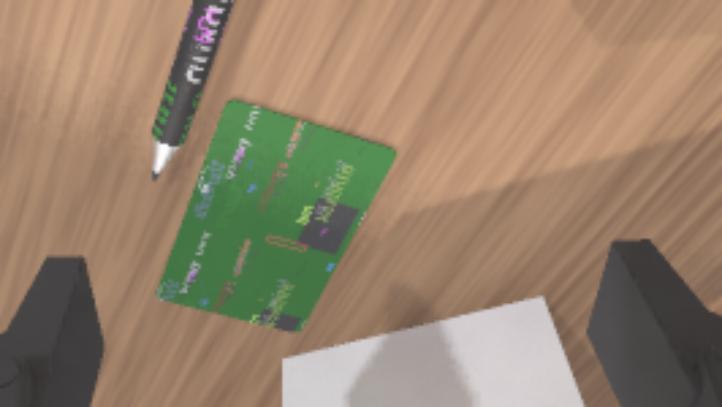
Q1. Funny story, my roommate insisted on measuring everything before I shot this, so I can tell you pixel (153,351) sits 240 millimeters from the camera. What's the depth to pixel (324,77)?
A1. About 182 millimeters.

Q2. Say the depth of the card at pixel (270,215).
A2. About 207 millimeters.

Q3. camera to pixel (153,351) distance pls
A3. 240 millimeters.

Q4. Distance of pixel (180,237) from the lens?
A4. About 210 millimeters.

